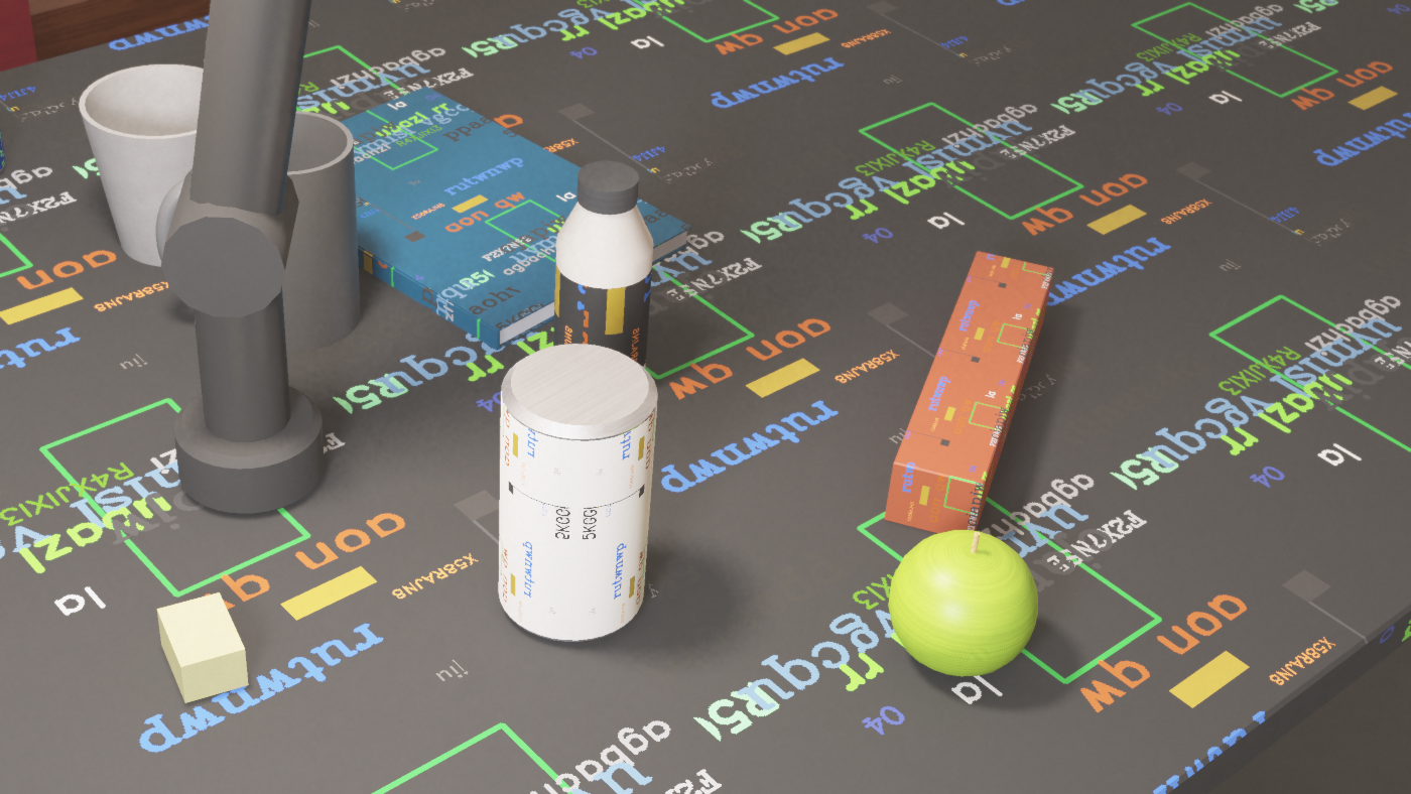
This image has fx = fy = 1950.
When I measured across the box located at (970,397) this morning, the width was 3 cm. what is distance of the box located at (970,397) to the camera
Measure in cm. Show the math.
True span = 3.0 cm (given)
Edges: (926, 380), (1014, 408)
Apparent span = √((1014 − 926)² + (408 − 380)²) = 92 px
Depth = focal length × true span ÷ apparent span = 1950 × 3.0 ÷ 92 = 63.6 cm
